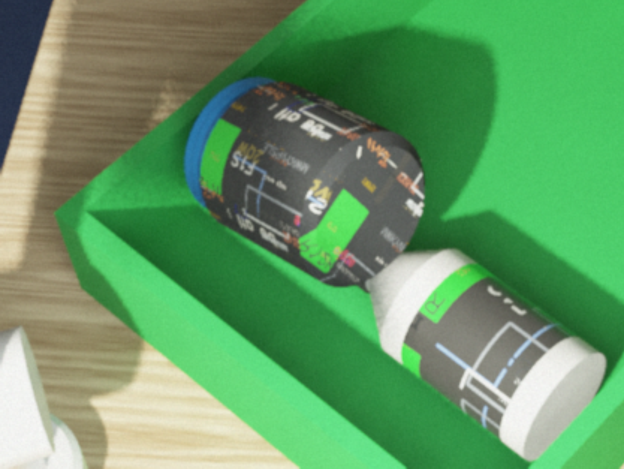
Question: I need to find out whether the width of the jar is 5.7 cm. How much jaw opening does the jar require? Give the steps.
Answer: Distance ~ 100.0 cm
Endpoints: (267, 250), (339, 107)
Apparent size = sqrt((339 - 267)**2 + (250 - 107)**2) = 160 px
Focal length ~ 1940 px
True size = distance * apparent size / focal length = 100.0 * 160 / 1940 = 8.2 cm
